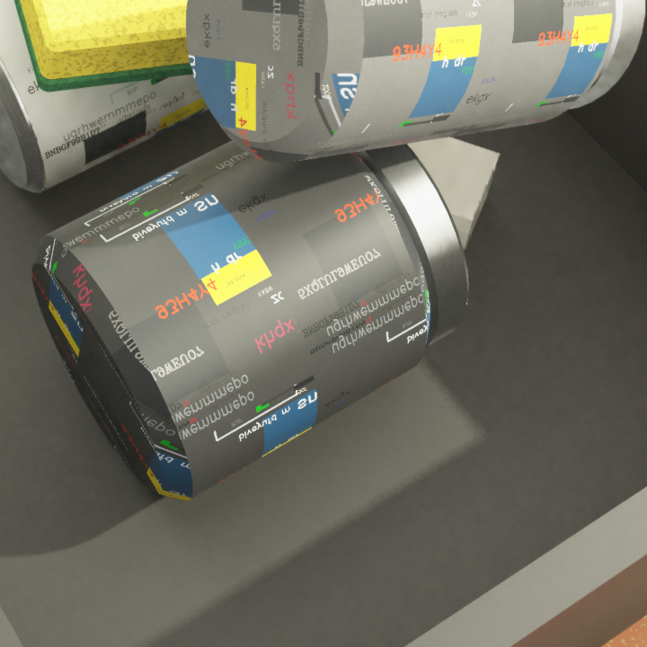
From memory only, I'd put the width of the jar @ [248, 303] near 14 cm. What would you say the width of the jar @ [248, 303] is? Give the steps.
Depth ≈ 38.9 cm
Endpoints: (186, 164), (330, 416)
Size in the image = sqrt((330 - 186)^2 + (416 - 164)^2) = 290 px
Focal length ≈ 1320 px
True size = depth * size in the image / focal length = 38.9 * 290 / 1320 = 8.5 cm
